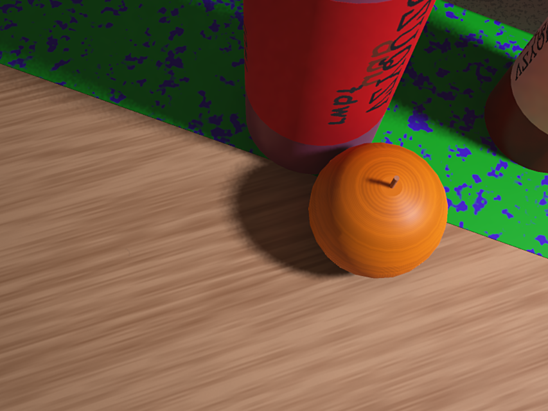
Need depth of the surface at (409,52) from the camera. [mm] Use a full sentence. The camera is separated from the surface at (409,52) by 253 mm.
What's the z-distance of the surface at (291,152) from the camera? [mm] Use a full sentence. The camera sees the surface at (291,152) at a depth of 321 mm.
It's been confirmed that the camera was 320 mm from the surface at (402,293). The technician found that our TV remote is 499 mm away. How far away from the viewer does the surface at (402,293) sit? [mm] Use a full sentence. The distance from the camera to the surface at (402,293) is 320 mm.
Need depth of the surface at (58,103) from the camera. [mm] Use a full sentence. The surface at (58,103) has a depth from the camera of 356 mm.
